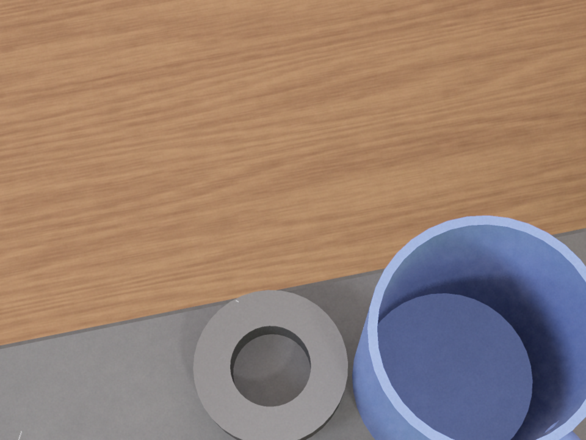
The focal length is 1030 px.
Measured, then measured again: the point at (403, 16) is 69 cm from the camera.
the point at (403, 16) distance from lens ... 69 cm
